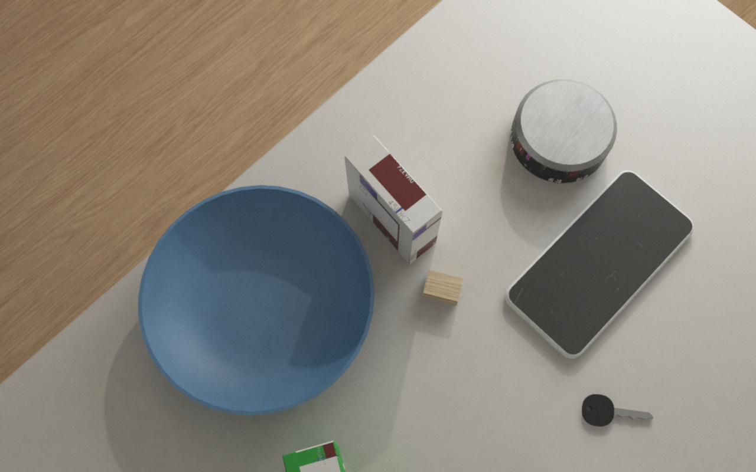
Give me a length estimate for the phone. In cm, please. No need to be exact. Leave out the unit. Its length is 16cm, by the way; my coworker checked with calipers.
16
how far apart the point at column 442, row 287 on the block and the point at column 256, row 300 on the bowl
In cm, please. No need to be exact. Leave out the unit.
15
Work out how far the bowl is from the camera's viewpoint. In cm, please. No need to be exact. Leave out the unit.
64
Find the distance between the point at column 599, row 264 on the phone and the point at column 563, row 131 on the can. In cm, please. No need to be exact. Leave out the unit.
11
